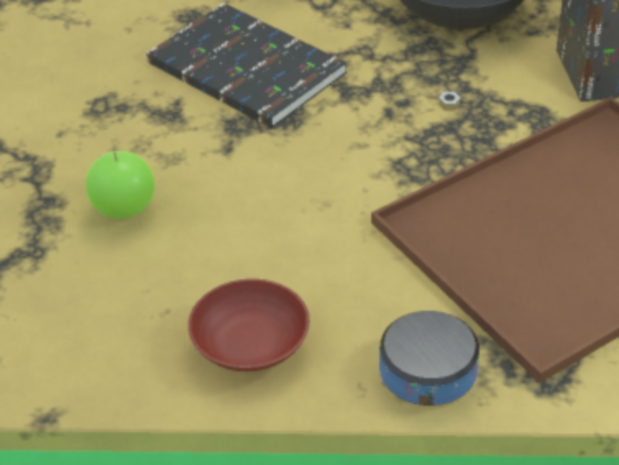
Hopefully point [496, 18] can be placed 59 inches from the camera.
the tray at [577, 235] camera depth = 51.3 inches
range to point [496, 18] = 59.6 inches
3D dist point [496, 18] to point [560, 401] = 20.4 inches
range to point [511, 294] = 49.1 inches
